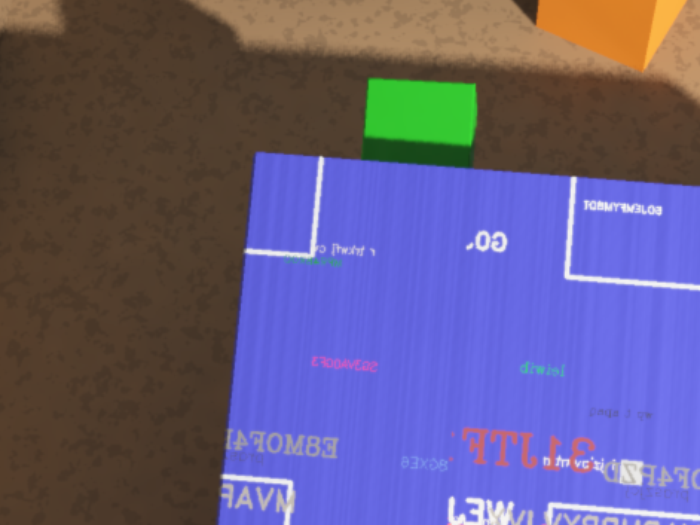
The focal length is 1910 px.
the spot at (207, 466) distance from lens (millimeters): 562
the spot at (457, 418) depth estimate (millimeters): 462
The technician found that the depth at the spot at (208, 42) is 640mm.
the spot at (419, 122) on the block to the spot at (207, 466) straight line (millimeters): 127
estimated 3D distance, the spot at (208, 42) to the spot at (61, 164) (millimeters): 67
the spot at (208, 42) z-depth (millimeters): 640
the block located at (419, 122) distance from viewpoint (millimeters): 500
